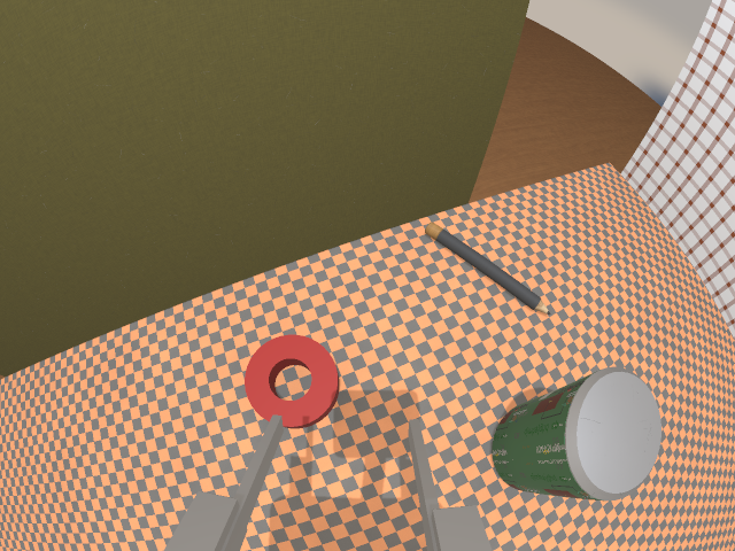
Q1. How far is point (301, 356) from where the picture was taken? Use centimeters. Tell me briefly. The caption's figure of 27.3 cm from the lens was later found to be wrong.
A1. The distance from the camera to point (301, 356) is 23.4 cm.

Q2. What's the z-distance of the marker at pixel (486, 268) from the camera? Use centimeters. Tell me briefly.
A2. Seen from the camera, the marker at pixel (486, 268) lies at a depth of 28.4 cm.

